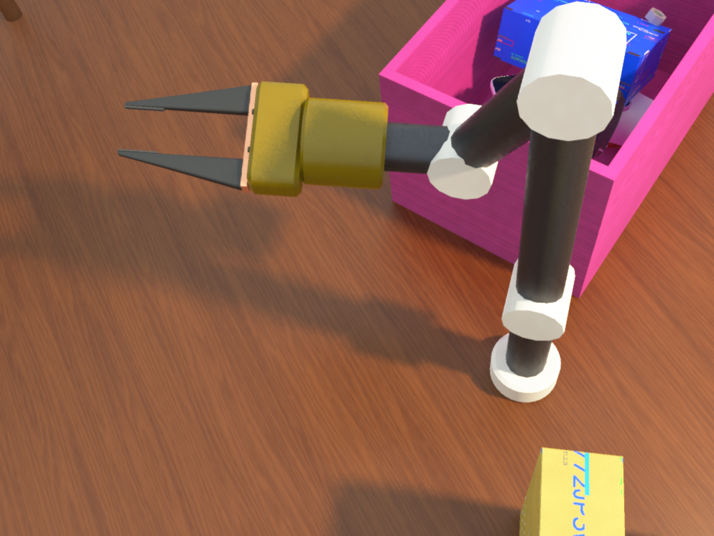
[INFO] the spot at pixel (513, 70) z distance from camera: 106 centimetres.
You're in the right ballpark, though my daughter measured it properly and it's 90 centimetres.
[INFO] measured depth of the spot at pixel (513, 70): 90 centimetres.
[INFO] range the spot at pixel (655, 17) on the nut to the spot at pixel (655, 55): 4 centimetres.
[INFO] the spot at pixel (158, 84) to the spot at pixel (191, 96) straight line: 42 centimetres.
